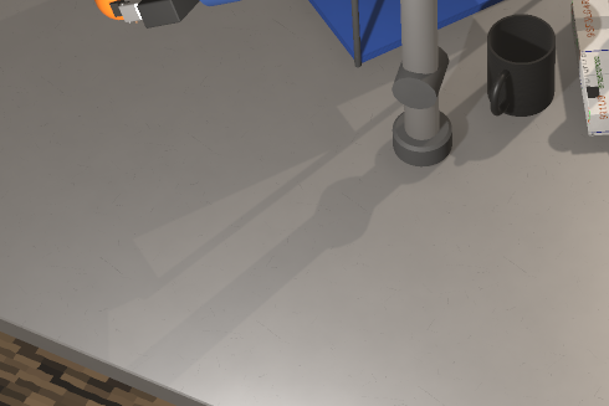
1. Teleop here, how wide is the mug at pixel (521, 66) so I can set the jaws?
approximately 0.08 m
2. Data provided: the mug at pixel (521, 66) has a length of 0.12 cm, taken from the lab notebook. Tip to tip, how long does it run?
That 0.12 cm doesn't fit this picture. I'd estimate 0.12 m.
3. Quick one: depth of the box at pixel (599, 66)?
approximately 3.62 m
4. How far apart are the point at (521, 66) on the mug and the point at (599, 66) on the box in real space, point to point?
approximately 0.12 m
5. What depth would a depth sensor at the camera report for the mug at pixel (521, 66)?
approximately 3.56 m
